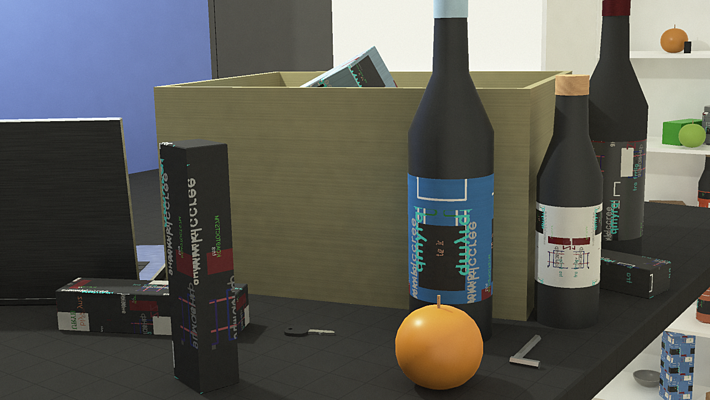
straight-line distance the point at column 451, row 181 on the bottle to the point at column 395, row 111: 0.129 m.
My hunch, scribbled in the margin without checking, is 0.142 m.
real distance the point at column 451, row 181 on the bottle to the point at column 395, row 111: 0.129 m.
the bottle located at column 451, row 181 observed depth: 0.732 m.
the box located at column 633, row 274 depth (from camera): 0.89 m.
